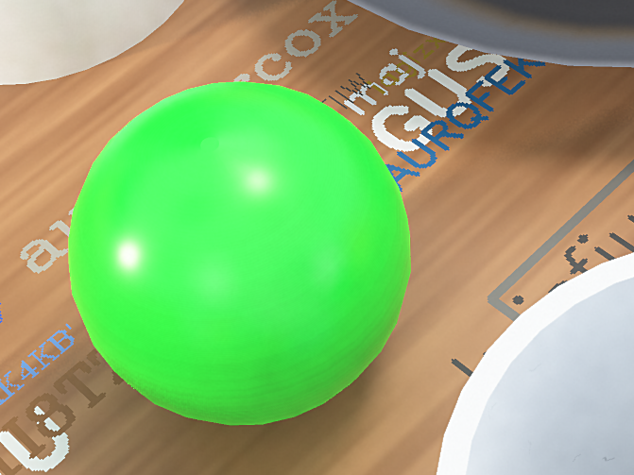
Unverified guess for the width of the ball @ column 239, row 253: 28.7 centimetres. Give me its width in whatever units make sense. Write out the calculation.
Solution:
Distance from the camera ≈ 26.7 cm
Edges: (69, 258), (410, 248)
Size in pixels = √((410 - 69)² + (258 - 248)²) = 341 px
Focal length ≈ 1670 px
Real size = distance from the camera × size in pixels / focal length = 26.7 × 341 / 1670 = 5.5 cm
